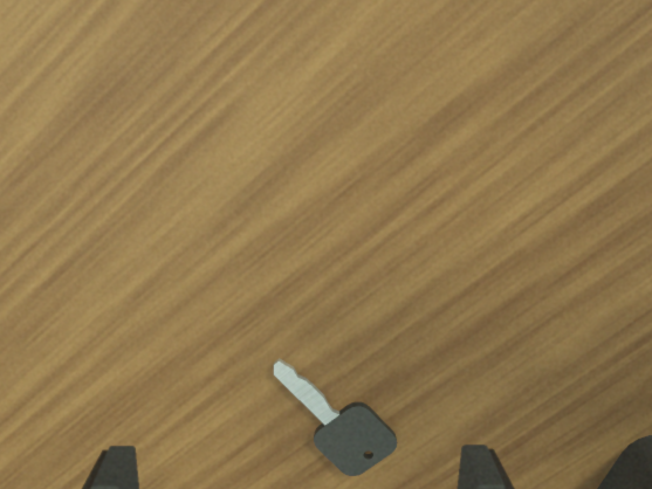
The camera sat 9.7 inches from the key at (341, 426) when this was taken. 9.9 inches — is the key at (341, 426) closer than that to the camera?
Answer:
Yes.
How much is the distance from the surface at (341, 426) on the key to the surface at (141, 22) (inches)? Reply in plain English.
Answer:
Straight line: 6.3 inches.
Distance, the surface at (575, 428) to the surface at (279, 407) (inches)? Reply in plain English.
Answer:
4.5 inches
